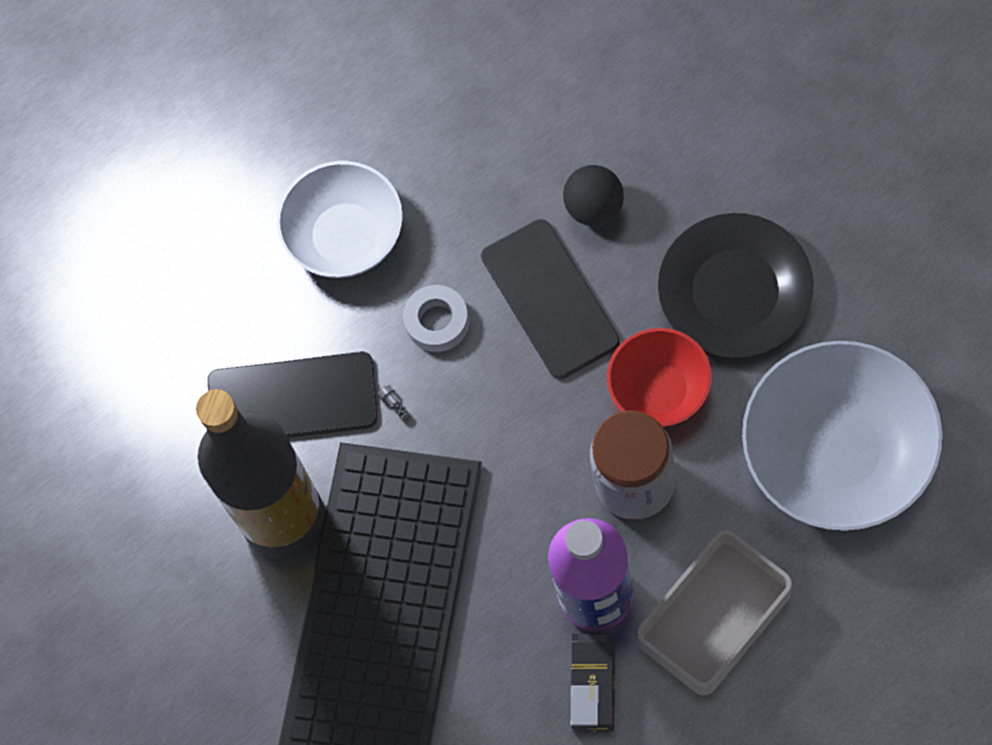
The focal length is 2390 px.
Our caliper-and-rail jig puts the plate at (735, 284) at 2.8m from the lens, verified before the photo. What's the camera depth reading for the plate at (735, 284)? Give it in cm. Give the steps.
Distance ≈ 280.0 cm (as stated)
Answer: 280.0 cm
